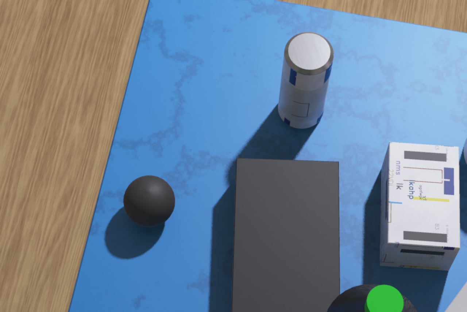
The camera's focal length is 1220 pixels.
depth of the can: 1.31 m
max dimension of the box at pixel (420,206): 0.13 m
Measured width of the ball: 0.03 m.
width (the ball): 0.03 m
